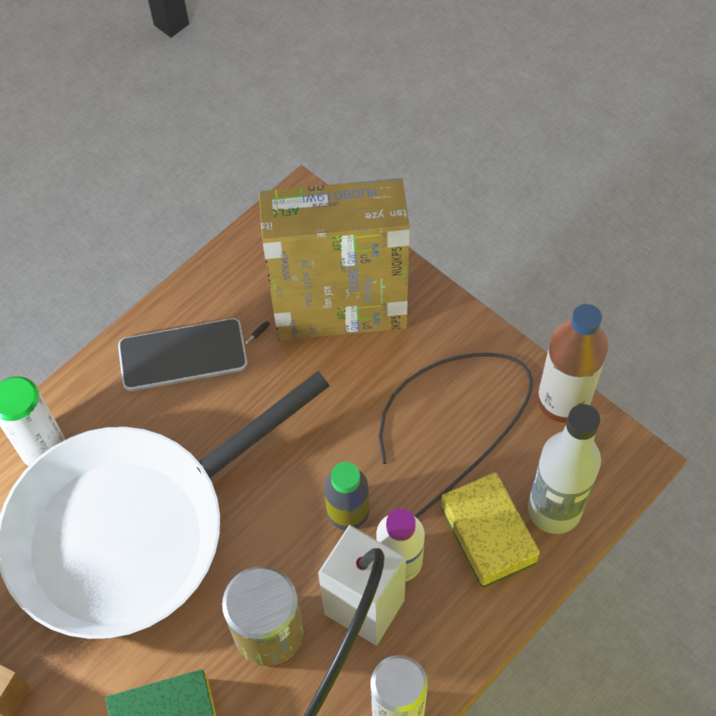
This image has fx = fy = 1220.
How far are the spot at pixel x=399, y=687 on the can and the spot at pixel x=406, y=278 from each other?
Between the spot at pixel x=399, y=687 on the can and the spot at pixel x=406, y=278, the distance is 46.2 centimetres.
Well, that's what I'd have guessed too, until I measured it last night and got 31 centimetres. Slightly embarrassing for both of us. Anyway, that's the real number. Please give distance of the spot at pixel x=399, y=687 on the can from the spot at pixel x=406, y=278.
The Euclidean distance from the spot at pixel x=399, y=687 on the can to the spot at pixel x=406, y=278 measures 31 centimetres.
